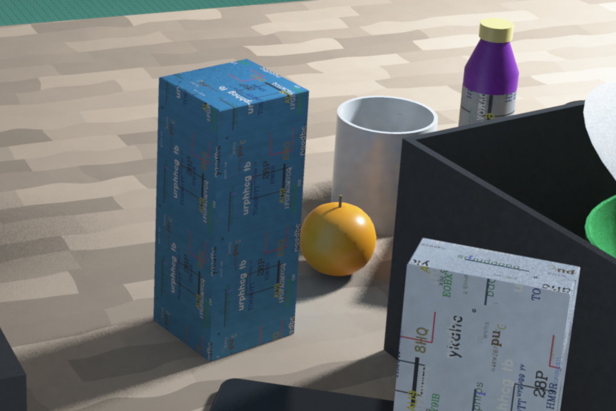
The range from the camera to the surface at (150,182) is 149 cm.
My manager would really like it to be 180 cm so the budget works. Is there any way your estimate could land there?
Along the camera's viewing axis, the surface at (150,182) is 149 cm out.
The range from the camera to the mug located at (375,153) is 139 cm.
